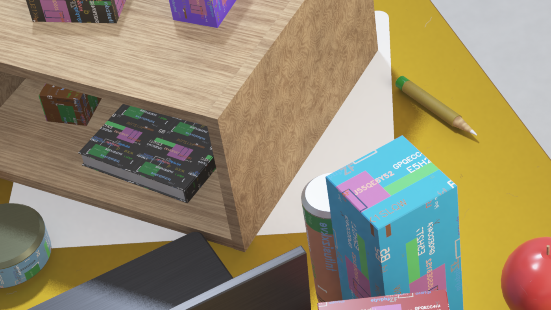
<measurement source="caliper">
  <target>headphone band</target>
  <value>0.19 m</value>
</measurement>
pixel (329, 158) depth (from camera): 1.42 m
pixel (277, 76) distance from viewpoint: 1.32 m
